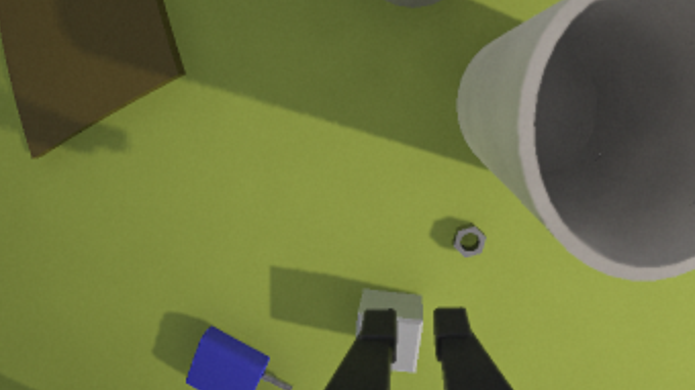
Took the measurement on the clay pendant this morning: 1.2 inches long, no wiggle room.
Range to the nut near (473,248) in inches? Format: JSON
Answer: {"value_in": 7.7}
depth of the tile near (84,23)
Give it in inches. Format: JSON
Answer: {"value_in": 7.6}
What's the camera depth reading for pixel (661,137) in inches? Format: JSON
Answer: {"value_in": 4.7}
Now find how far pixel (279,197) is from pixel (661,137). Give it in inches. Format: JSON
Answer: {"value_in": 6.2}
